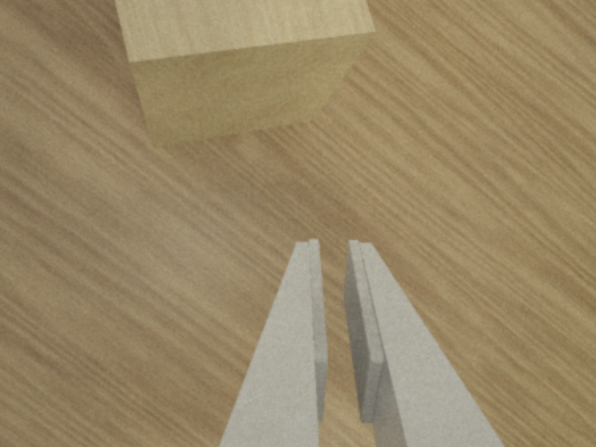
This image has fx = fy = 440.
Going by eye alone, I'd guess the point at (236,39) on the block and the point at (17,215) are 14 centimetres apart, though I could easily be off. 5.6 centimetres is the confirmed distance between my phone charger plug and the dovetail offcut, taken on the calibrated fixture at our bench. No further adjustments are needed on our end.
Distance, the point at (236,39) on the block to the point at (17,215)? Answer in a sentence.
My estimate is 8.7 centimetres.
